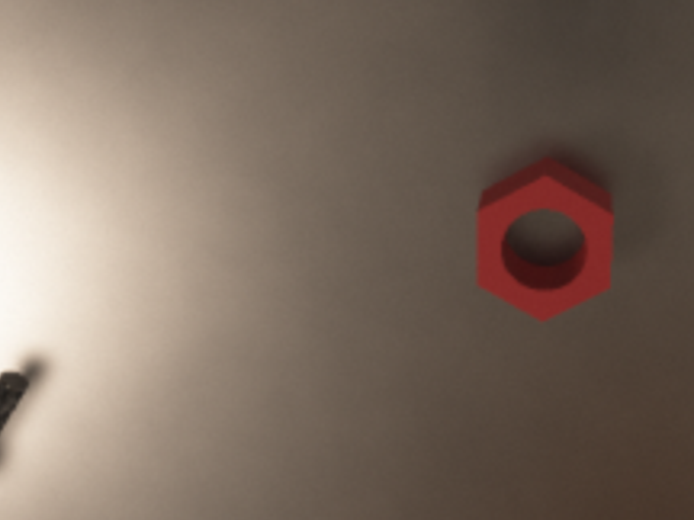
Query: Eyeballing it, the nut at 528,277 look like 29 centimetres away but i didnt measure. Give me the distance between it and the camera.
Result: It's roughly 30.5 centimetres from the lens.
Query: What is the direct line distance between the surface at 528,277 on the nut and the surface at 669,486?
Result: About 7.5 centimetres, straight-line.
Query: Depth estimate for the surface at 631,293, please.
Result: 31.3 centimetres or so.
